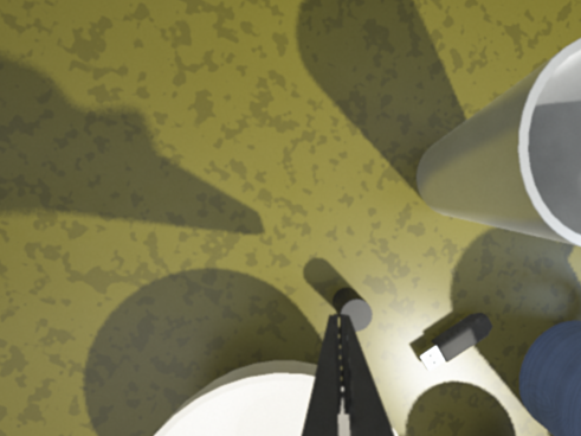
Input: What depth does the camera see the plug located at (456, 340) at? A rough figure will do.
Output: Roughly 6 in.
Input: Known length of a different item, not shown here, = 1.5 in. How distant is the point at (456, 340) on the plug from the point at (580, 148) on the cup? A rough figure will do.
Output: About 5 in, straight-line.
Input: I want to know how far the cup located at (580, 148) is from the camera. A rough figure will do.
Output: The depth is 4 in.
